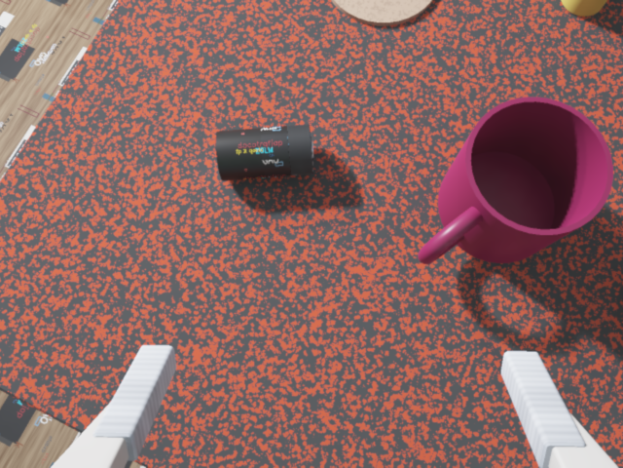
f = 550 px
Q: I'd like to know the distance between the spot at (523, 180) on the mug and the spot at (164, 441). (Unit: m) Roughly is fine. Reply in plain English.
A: The distance is about 0.29 m.
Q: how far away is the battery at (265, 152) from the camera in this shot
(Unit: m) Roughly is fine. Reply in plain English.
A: I'd estimate 0.35 m.
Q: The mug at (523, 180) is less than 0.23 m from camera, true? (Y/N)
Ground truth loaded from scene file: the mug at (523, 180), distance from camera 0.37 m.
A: N
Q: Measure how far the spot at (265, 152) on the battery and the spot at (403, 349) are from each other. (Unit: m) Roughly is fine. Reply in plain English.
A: 0.15 m
